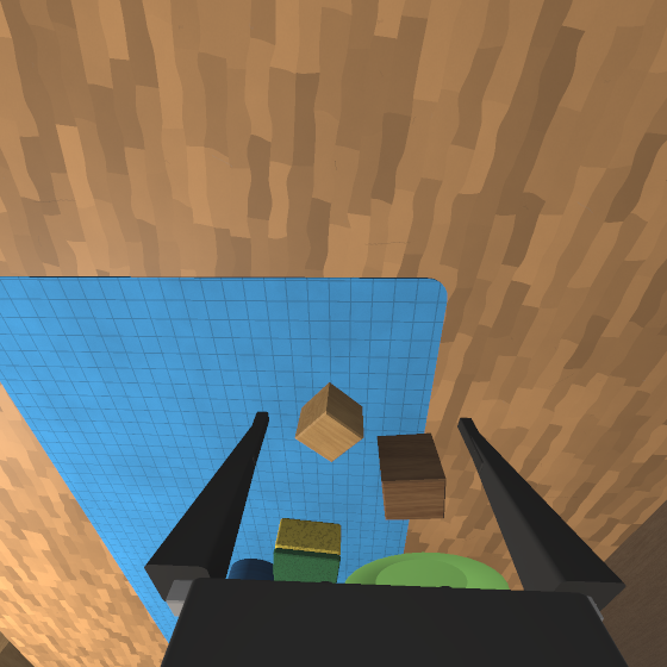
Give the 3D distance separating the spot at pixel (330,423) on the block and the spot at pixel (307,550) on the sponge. Around 6.8 inches.
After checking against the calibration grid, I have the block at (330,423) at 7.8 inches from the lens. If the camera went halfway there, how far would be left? It works out to 3.9 inches.
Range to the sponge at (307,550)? Depth: 11.1 inches.
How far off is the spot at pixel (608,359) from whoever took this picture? That's 8.1 inches.
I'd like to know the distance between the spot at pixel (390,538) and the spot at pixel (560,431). 8.1 inches
